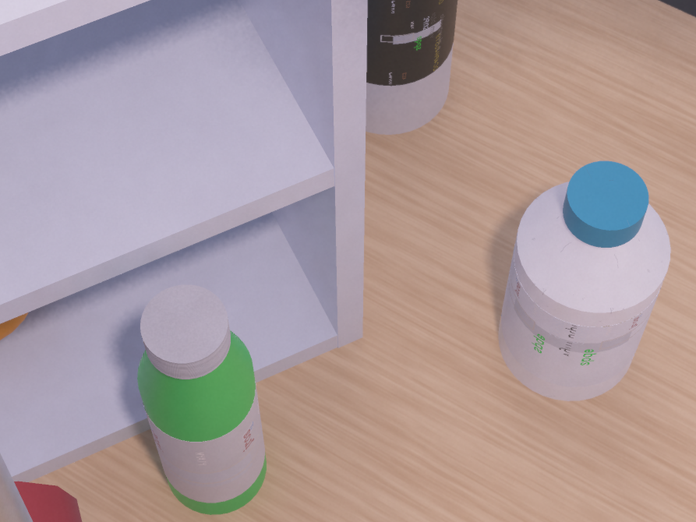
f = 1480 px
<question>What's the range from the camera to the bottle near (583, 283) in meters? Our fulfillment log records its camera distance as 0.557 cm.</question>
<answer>I think there's been a mix-up: it looks like 0.557 metres, not 0.557 cm.</answer>
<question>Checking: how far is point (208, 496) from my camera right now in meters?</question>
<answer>Around 0.592 metres.</answer>
